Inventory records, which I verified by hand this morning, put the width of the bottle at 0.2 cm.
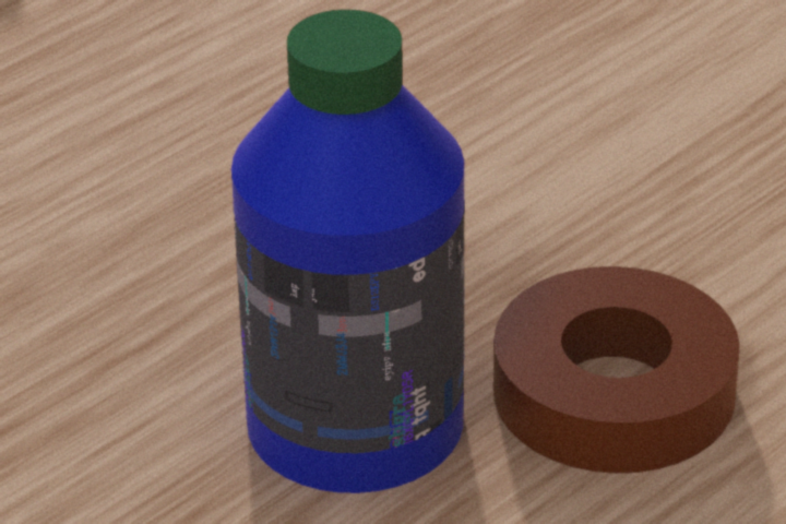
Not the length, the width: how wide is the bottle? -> Roughly 6.1 cm. The 0.2 cm figure must have the wrong number or unit.
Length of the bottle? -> 13.8 cm.
